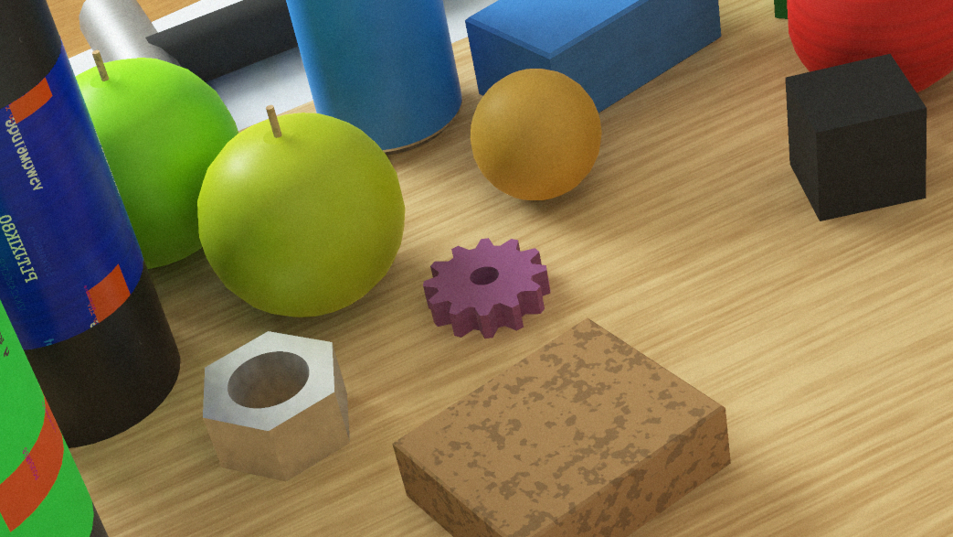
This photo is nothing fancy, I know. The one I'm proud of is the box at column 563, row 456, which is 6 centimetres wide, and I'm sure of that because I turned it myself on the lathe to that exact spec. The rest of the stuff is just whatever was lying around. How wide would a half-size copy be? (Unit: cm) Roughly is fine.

3 centimetres.

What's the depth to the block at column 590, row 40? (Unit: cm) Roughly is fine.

46 centimetres.

